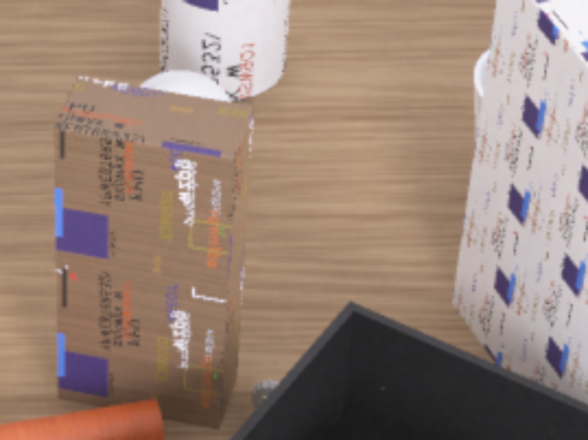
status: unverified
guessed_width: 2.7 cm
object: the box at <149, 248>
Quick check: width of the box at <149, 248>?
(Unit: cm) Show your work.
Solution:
Distance from the camera ~ 119.0 cm
Edges: (57, 247), (244, 258)
Span in pixels = sqrt((244 - 57)**2 + (258 - 247)**2) = 187 px
Focal length ~ 2450 px
Physical span = distance from the camera * span in pixels / focal length = 119.0 * 187 / 2450 = 9.1 cm
